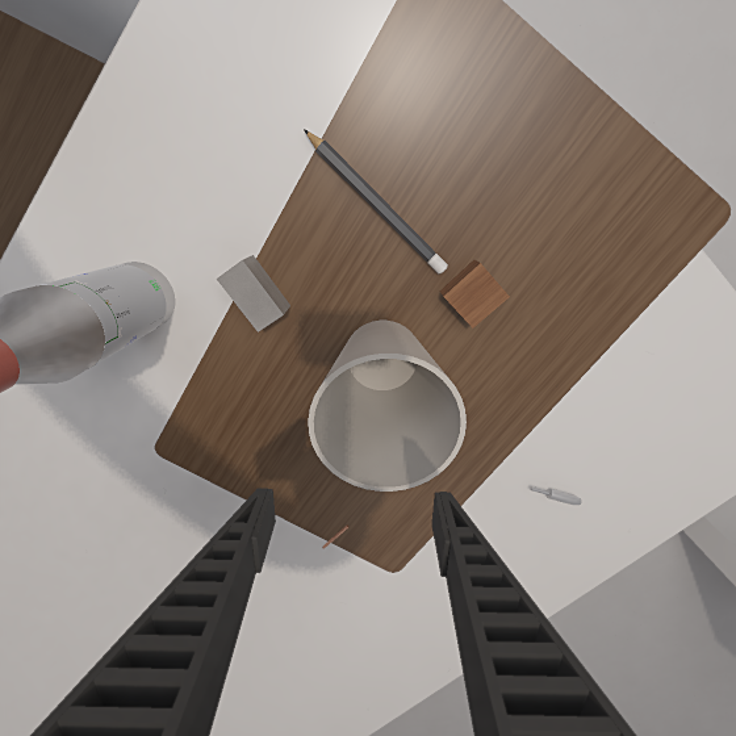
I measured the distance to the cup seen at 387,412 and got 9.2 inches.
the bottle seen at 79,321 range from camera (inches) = 6.4
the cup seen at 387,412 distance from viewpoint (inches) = 9.2
